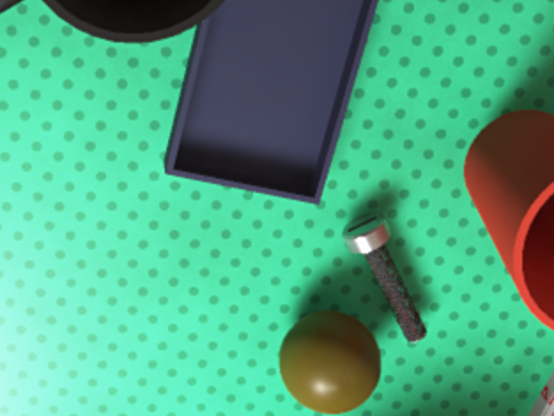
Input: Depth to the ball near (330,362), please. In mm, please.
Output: ~463mm
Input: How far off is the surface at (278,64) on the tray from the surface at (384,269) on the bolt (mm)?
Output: ~98mm
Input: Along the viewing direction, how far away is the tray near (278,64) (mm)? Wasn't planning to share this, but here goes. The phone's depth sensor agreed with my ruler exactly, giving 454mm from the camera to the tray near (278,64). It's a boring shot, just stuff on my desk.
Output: 454mm
